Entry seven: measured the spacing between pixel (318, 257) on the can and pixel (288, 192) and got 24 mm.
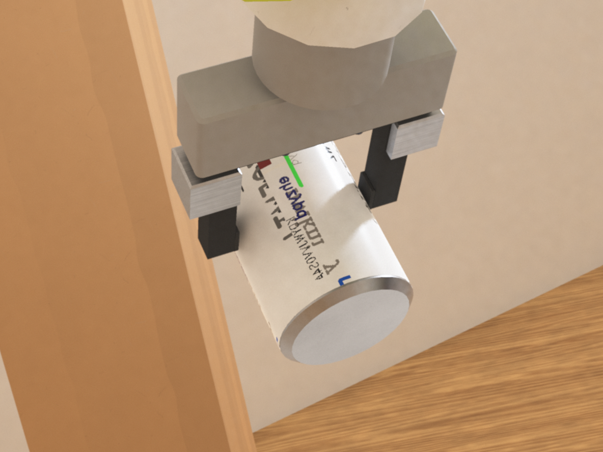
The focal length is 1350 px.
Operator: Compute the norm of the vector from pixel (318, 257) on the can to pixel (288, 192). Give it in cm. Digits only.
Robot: 2.4
